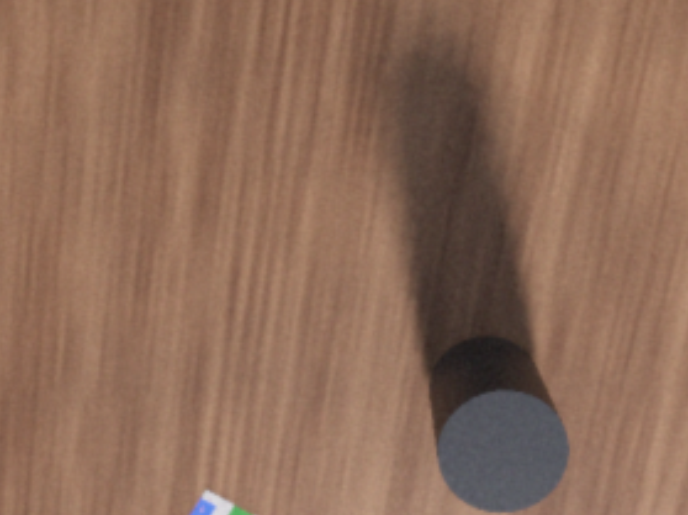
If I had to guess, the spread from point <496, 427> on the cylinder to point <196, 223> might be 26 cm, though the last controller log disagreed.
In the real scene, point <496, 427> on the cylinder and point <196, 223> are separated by 9.2 cm, point to point.
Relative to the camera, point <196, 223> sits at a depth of 26.9 cm.
